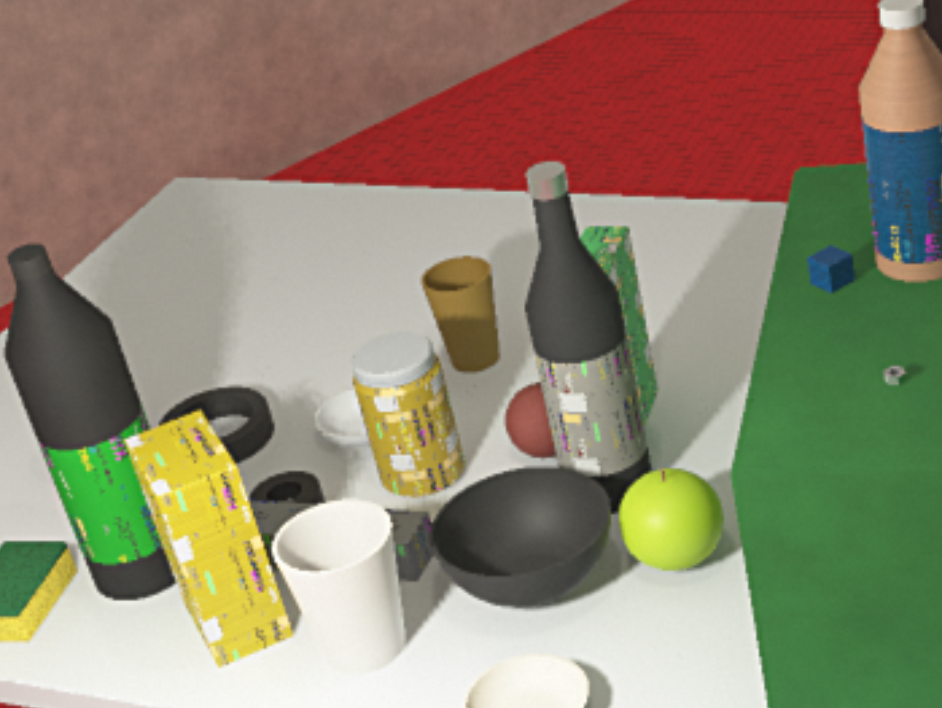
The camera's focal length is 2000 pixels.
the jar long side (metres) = 0.14
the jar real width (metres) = 0.07
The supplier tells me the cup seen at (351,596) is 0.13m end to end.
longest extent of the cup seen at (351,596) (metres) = 0.13
